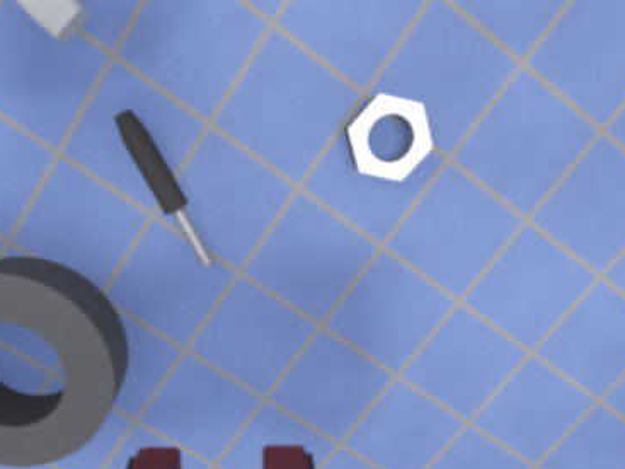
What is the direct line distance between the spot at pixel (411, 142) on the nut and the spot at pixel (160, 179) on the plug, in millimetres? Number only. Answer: 67
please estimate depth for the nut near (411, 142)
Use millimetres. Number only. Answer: 151
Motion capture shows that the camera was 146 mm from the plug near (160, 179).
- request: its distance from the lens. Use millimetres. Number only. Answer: 146
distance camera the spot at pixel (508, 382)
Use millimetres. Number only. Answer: 177
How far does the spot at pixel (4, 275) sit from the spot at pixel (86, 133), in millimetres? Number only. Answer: 44
